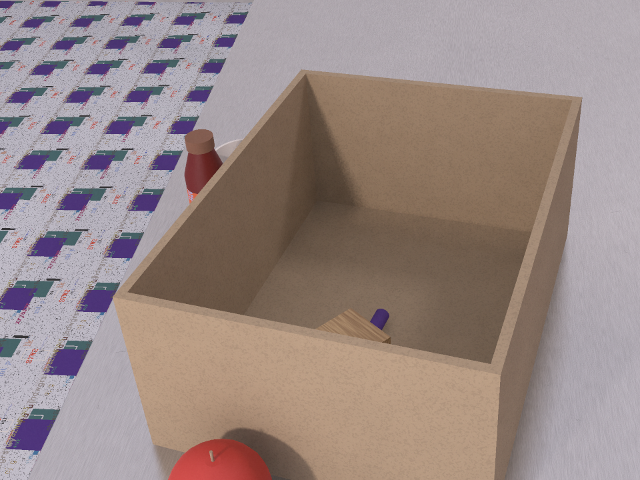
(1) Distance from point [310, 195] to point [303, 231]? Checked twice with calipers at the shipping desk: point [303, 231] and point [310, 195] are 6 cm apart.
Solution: 6 cm
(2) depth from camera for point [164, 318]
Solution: 86 cm
